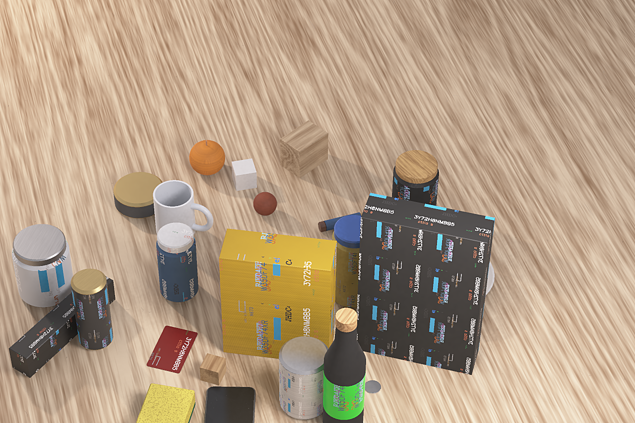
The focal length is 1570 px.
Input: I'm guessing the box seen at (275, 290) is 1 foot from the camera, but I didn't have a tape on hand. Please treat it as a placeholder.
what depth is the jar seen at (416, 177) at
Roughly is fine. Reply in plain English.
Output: Close to 8 feet.
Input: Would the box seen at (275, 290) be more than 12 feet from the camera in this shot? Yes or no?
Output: No
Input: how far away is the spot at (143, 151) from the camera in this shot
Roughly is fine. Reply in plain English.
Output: The spot at (143, 151) sits about 9 feet away.
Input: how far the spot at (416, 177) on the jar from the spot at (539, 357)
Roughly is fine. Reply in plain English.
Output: 1 foot or so.
